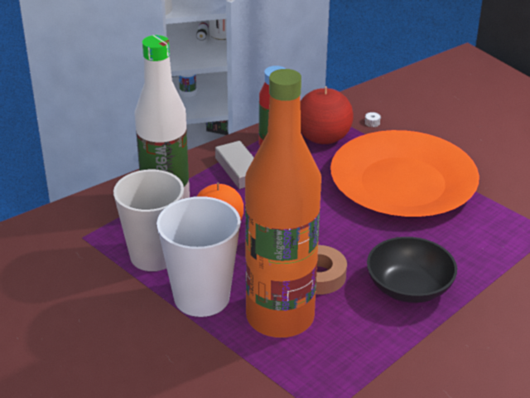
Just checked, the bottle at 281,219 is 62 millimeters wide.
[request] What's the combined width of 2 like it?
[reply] 124 millimeters.
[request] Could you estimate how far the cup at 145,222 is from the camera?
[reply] 942 millimeters.
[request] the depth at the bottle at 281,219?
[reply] 836 millimeters.
